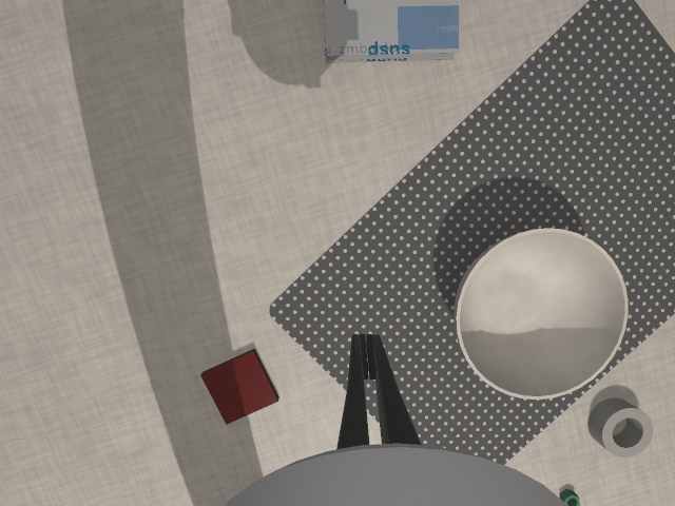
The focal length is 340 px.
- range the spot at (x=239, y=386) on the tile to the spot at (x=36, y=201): 256 mm
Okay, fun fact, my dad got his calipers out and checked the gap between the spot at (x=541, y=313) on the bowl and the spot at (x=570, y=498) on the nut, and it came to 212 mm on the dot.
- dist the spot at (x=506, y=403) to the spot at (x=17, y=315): 514 mm
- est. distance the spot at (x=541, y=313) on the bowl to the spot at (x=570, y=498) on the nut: 212 mm
